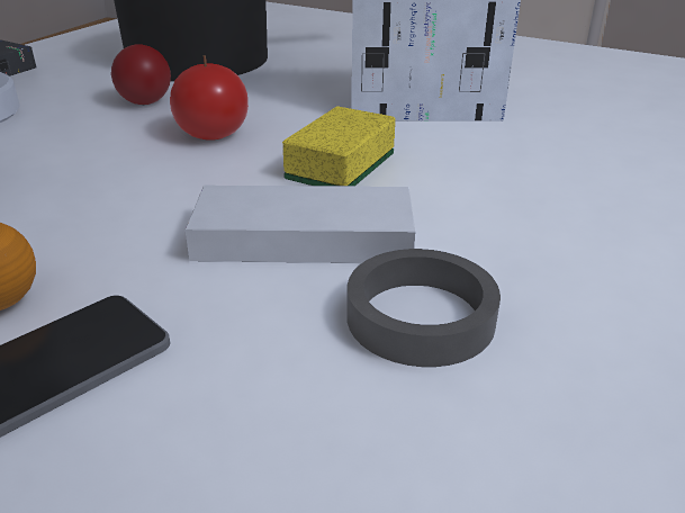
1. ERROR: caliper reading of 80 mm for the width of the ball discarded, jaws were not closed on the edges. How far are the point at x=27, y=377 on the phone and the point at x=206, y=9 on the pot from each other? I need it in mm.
roughly 574 mm
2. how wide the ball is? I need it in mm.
roughly 64 mm
